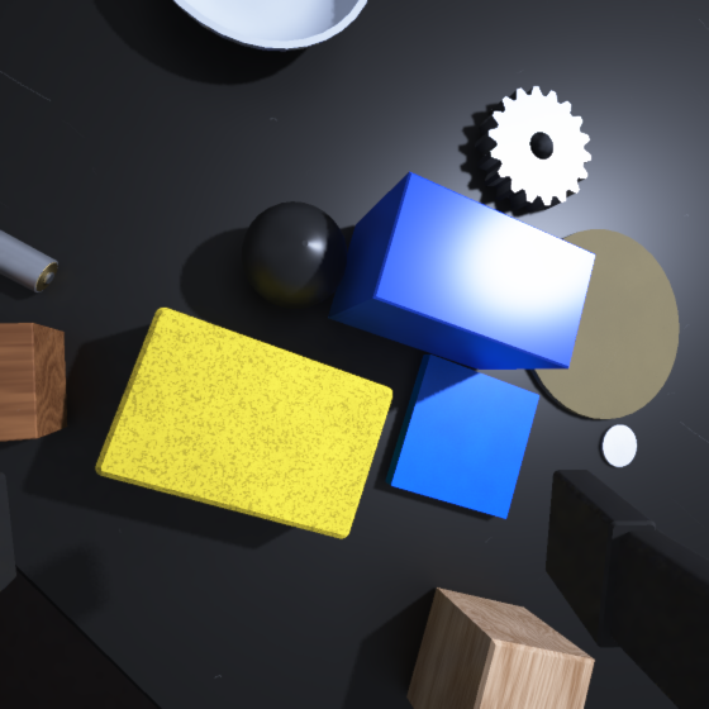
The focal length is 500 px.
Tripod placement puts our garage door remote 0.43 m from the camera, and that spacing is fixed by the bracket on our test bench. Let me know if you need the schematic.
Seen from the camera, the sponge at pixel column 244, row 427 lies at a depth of 0.179 m.
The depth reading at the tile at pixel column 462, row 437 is 0.238 m.
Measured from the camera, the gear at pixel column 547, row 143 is 0.255 m away.
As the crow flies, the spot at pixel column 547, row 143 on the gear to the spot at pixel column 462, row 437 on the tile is 0.156 m.
